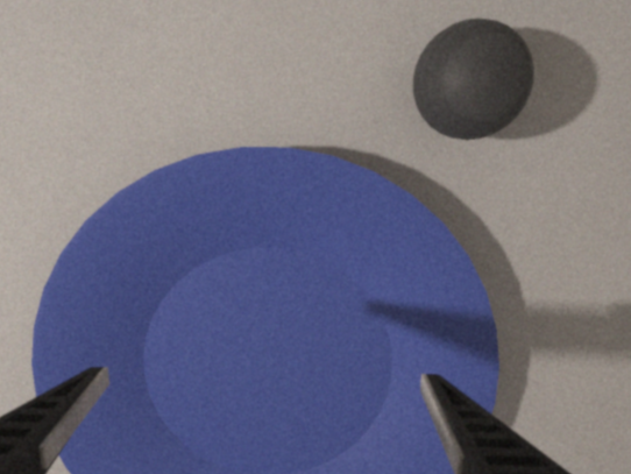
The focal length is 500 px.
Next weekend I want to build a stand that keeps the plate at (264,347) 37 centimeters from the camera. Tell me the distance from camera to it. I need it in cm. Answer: approx. 21.5 centimeters
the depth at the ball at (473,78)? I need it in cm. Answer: approx. 16 centimeters
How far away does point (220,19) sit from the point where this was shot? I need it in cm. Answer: approx. 19 centimeters
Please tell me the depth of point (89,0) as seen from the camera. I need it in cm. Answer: approx. 18.7 centimeters
